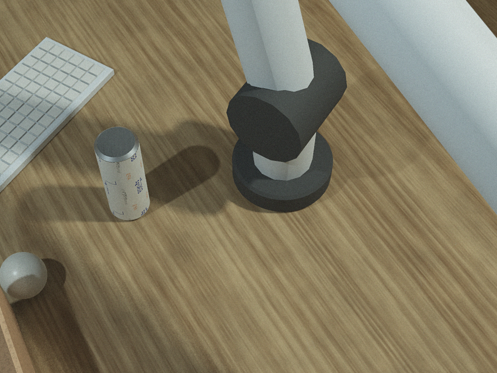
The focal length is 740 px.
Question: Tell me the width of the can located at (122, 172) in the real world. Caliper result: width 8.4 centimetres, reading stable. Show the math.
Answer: True span ≈ 8.4 cm (from the question)
Answer: 8.4 cm
